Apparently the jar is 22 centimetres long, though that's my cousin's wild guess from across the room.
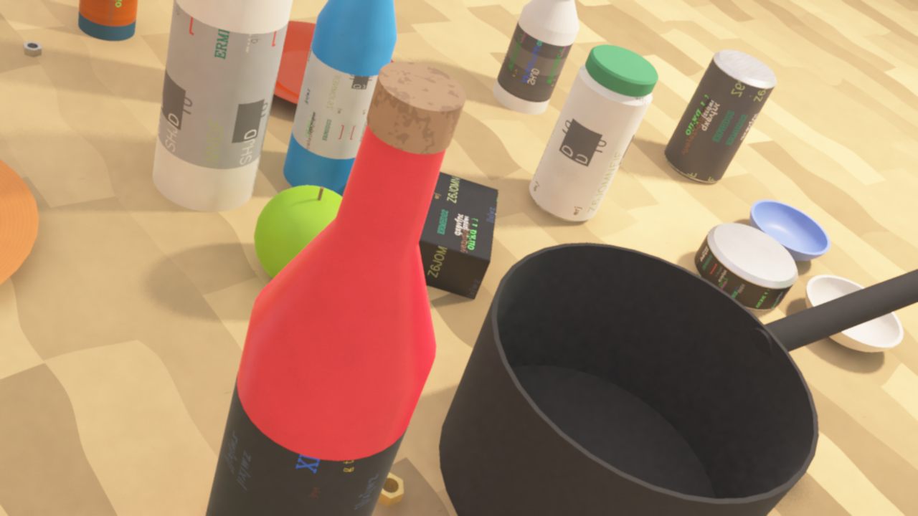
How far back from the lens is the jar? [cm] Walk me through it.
Actual size ≈ 15.4 cm
Edges: (551, 215), (631, 51)
Size in the image = sqrt((631 - 551)^2 + (215 - 51)^2) = 182 px
Focal length ≈ 940 px
Depth = focal length * actual size / size in the image = 940 * 15.4 / 182 = 79.5 cm
